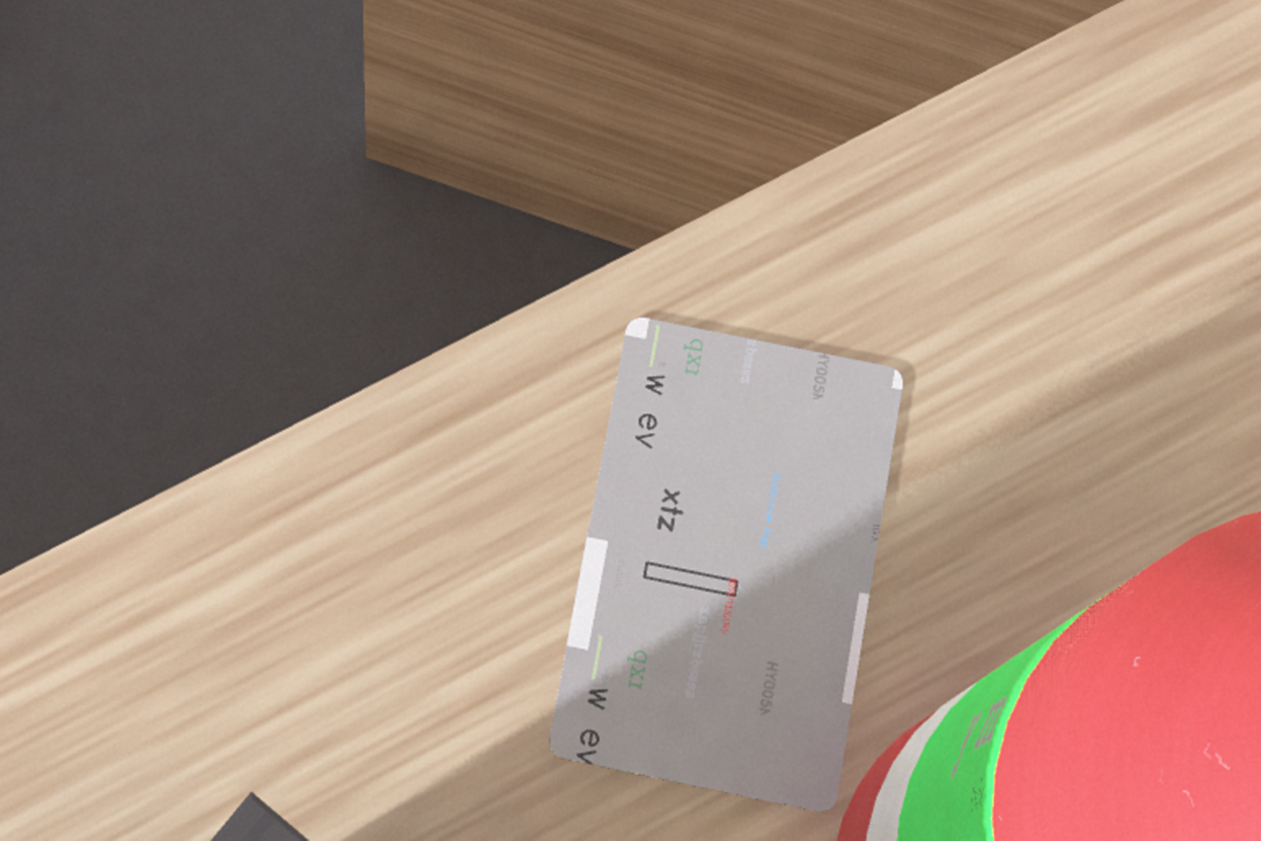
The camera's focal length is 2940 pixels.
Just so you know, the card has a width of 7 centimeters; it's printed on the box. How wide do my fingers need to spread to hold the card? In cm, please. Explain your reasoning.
True size ≈ 7.0 cm (from the question)
No estimate is needed, so the answer is 7.0 cm.
